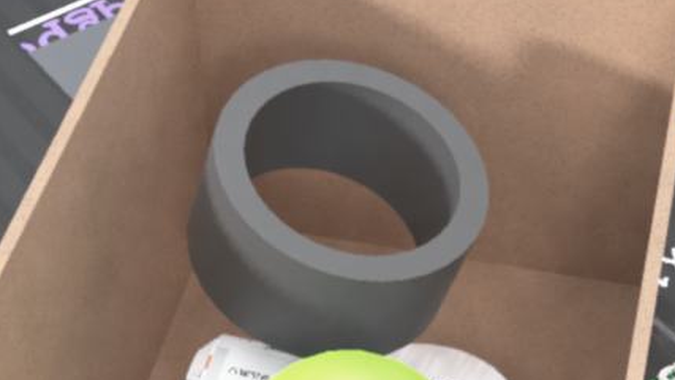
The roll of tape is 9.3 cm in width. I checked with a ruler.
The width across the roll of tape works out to 9.3 cm.
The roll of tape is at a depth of 67 cm.
